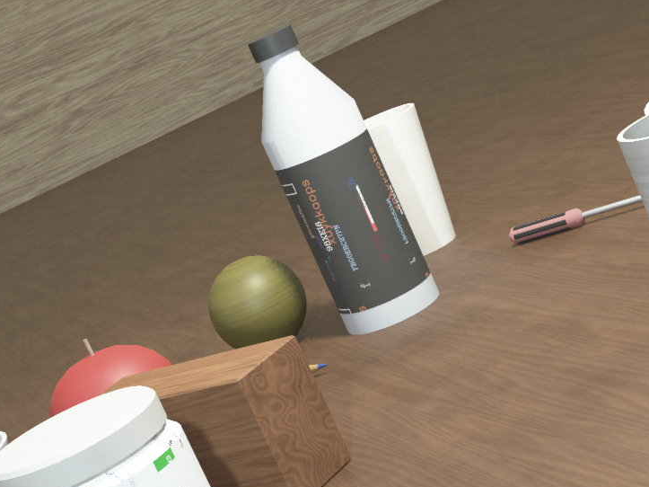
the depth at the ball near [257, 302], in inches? 40.3 inches
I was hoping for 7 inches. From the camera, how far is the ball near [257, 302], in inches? 40.3 inches
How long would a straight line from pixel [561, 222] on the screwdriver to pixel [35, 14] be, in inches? 99.8 inches
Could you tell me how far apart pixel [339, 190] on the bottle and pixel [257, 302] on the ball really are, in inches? 4 inches
